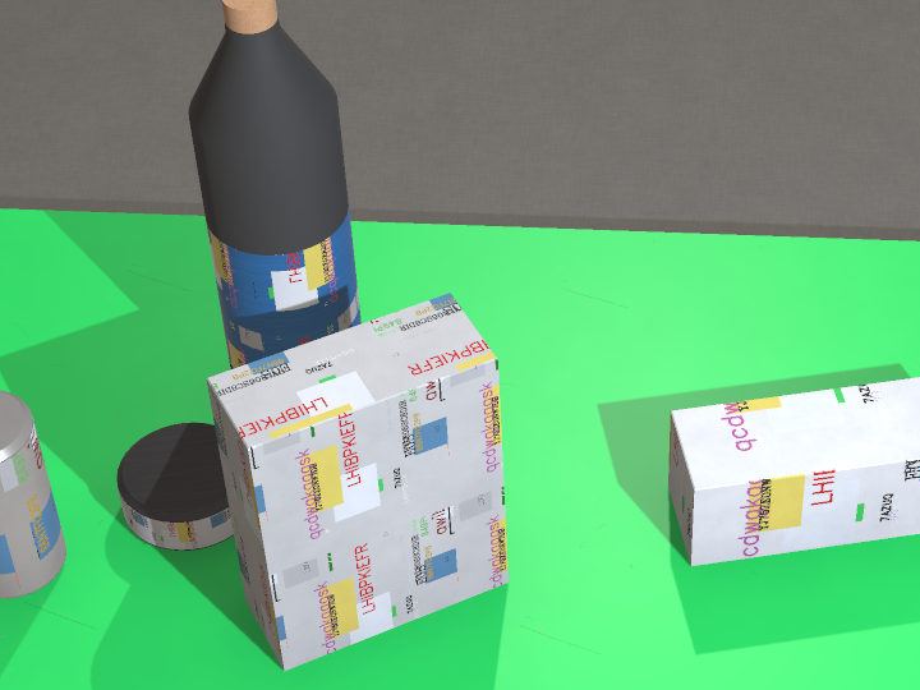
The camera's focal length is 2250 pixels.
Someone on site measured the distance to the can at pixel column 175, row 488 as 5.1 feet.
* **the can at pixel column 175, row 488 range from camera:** 5.1 feet
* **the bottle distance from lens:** 4.8 feet
